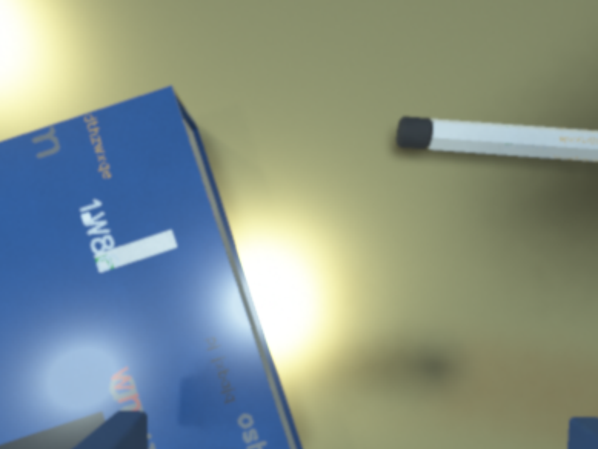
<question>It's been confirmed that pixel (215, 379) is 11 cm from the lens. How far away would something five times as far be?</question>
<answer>That would be 55 cm.</answer>
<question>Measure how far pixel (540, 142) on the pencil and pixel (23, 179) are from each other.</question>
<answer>Straight line: 13.3 cm.</answer>
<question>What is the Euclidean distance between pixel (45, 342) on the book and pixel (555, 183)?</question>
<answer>It comes to 14.2 cm.</answer>
